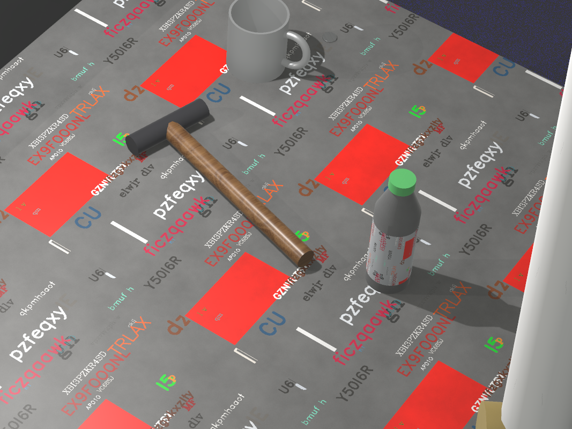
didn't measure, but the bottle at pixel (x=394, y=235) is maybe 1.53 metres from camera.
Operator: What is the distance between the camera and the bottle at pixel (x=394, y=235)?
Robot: That's 2.12 metres.
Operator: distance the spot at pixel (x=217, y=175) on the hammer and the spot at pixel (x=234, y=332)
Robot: About 0.22 metres apart.
